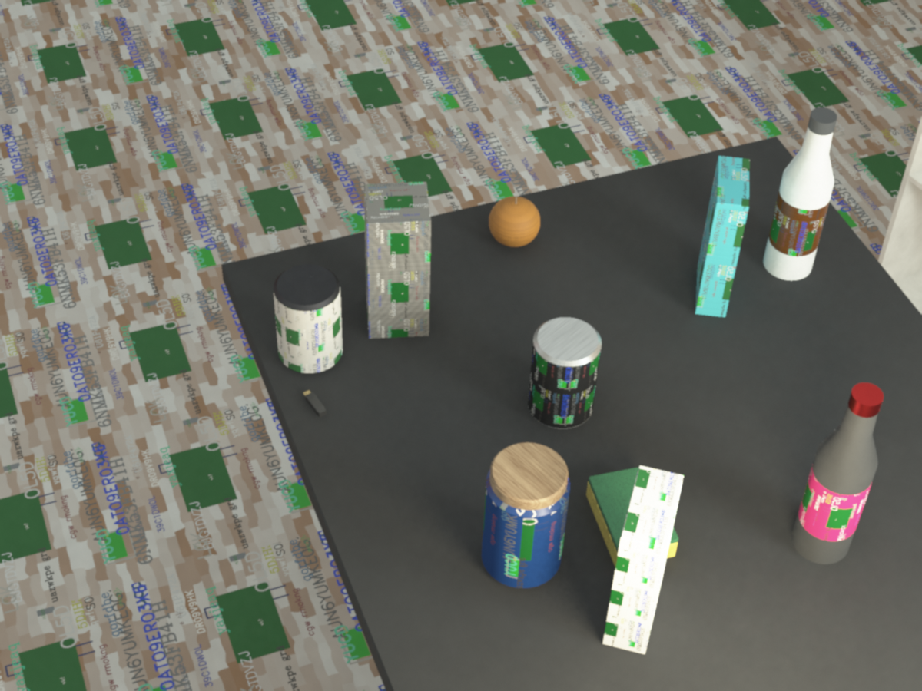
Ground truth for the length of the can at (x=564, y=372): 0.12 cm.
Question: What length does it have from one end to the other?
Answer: I think there's been a mix-up: it looks like 0.12 meters, not 0.12 cm.

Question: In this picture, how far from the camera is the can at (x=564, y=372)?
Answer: roughly 1.68 meters

